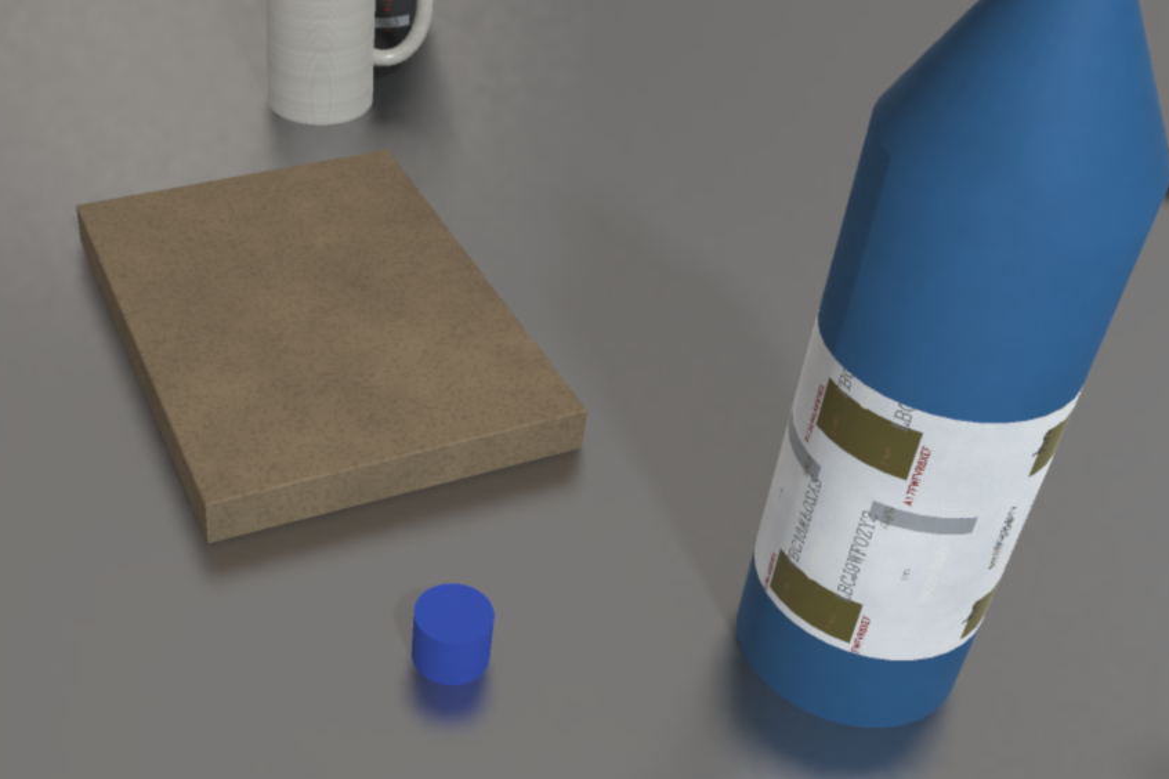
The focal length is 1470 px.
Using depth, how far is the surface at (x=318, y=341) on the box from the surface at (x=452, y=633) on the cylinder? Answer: 19 cm.
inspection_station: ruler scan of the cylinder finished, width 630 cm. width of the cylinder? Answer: That 630 cm doesn't fit this picture. I'd estimate 3 cm.
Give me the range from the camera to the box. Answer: 70.2 cm.
